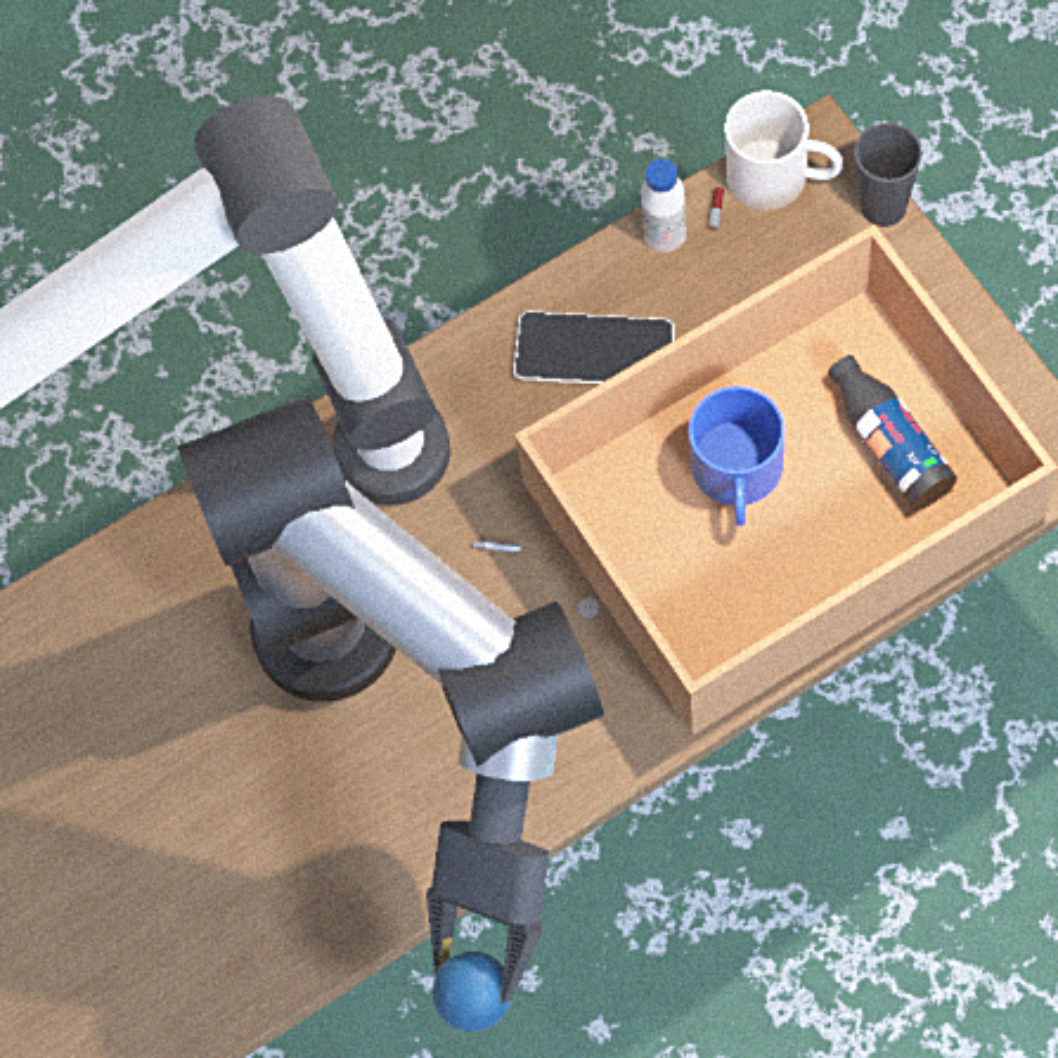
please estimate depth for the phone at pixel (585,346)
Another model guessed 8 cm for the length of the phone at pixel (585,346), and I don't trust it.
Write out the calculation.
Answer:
Physical size: about 13.2 cm
Opposite edges: (517, 345), (652, 353)
Size in the image = sqrt((652 - 517)^2 + (353 - 345)^2) = 135 px
Focal length: about 2900 px
Depth = focal length * physical size / size in the image = 2900 * 13.2 / 135 = 283.6 cm
